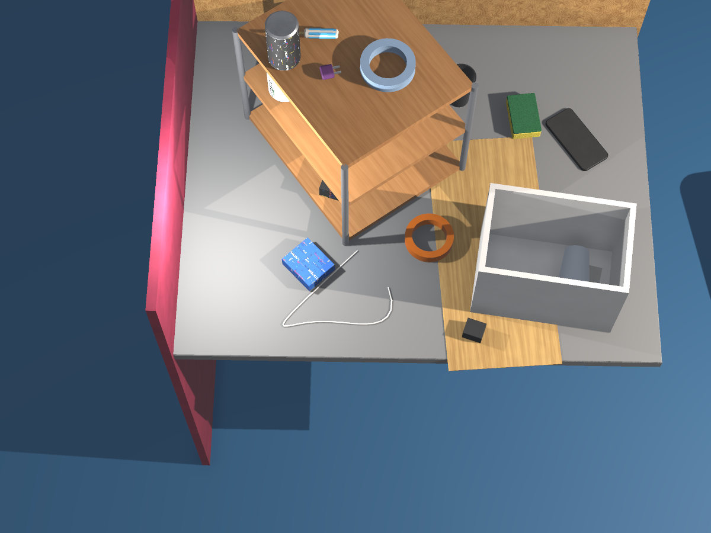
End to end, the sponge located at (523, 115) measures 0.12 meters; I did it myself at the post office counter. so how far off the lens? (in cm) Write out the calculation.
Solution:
Real size ≈ 12.0 cm (from the question)
Edge pixels: (519, 94), (527, 137)
Size in pixels = √((527 − 519)² + (137 − 94)²) = 44 px
Focal length ≈ 1390 px
Depth = focal length × real size / size in pixels = 1390 × 12.0 / 44 = 379.1 cm
